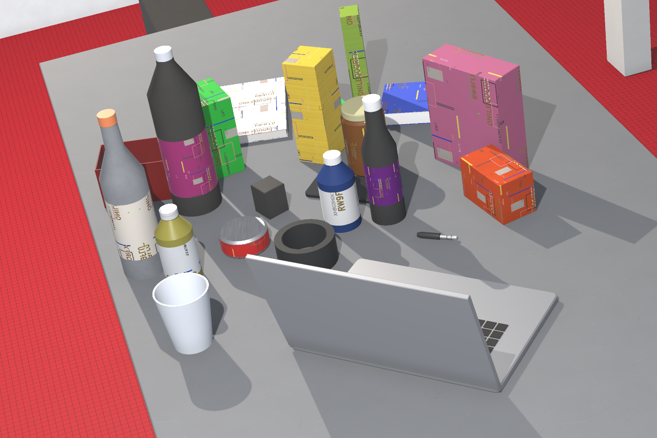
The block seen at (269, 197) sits 2.6 m from the camera.
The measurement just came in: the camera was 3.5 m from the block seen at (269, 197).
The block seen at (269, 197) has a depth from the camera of 3.5 m.
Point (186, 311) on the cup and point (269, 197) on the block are 0.5 m apart.
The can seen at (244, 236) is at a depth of 3.4 m.
